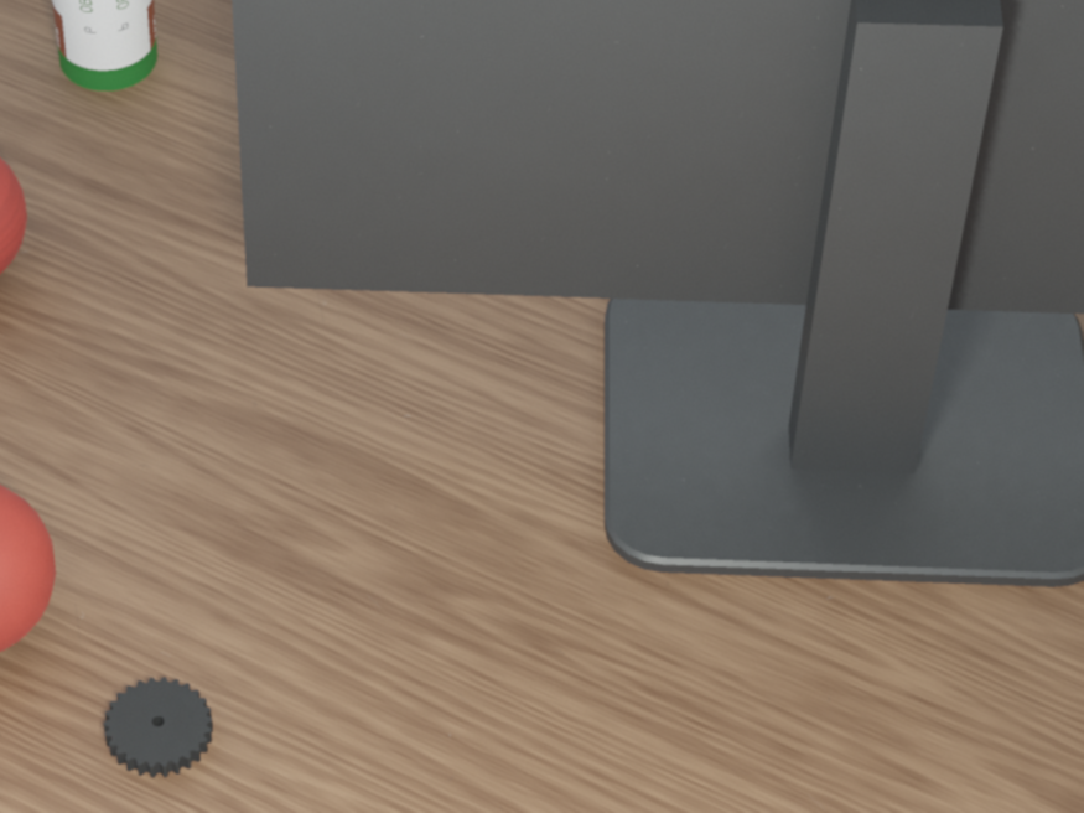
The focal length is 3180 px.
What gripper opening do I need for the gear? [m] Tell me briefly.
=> I'd put it at 0.05 m.
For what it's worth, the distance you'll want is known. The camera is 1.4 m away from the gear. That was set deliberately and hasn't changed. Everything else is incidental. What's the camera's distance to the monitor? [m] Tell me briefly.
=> It's 1.38 m away.
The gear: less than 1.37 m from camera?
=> no
